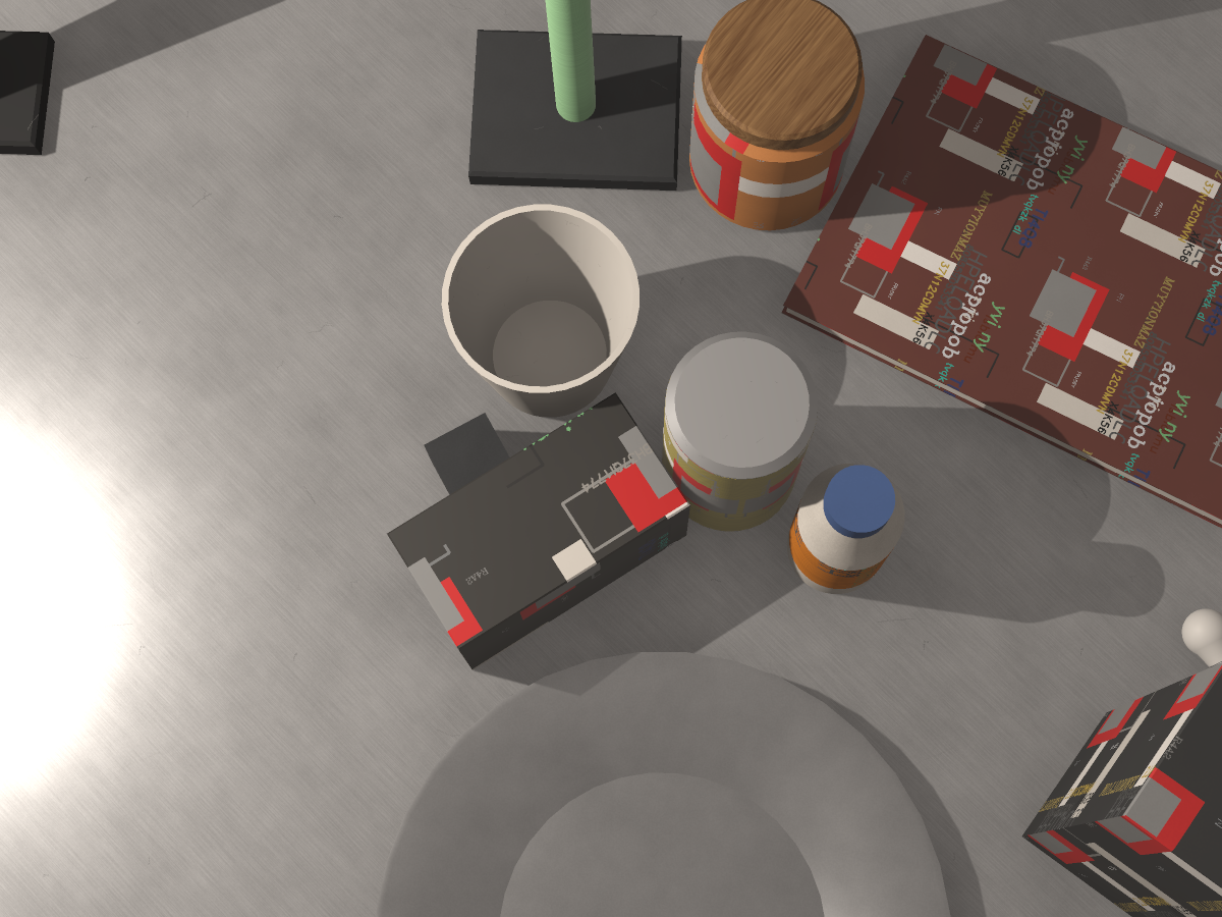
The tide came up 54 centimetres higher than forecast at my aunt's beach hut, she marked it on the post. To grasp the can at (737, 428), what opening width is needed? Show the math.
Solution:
Distance from the camera ≈ 80.9 cm
Edge pixels: (665, 407), (804, 454)
Span in the image = sqrt((804 - 665)^2 + (454 - 407)^2) = 147 px
Focal length ≈ 1880 px
Actual span = distance from the camera * span in the image / focal length = 80.9 * 147 / 1880 = 6.3 cm
